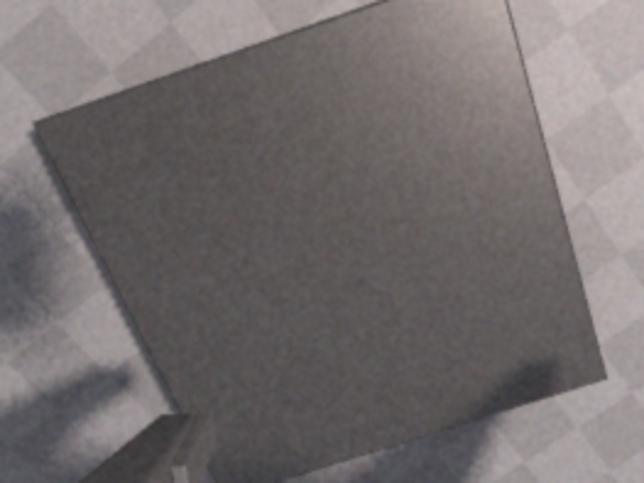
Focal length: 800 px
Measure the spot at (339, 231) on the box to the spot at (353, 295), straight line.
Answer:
My estimate is 0.7 inches.
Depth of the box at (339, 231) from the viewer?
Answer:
Close to 8 inches.
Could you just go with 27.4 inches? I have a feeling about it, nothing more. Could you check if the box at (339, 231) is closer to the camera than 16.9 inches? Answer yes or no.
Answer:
Yes.
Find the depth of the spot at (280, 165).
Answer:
About 7.9 inches from the camera.
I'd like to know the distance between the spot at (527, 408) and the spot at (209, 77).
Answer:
Somewhere around 5.2 inches.
